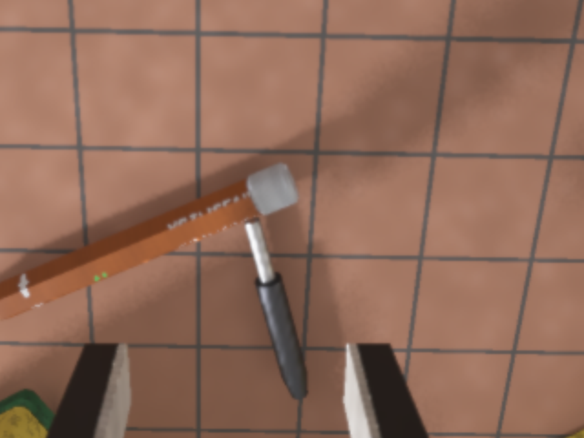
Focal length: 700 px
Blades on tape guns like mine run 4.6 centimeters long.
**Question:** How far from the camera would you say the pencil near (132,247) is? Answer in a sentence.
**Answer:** The range from the camera to the pencil near (132,247) is 17 centimeters.

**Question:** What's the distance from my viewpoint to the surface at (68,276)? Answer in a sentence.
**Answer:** Seen from the camera, the surface at (68,276) lies at a depth of 17.2 centimeters.

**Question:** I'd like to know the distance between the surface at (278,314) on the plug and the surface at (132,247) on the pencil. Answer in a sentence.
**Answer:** A straight line from the surface at (278,314) on the plug to the surface at (132,247) on the pencil would be 4.2 centimeters long.

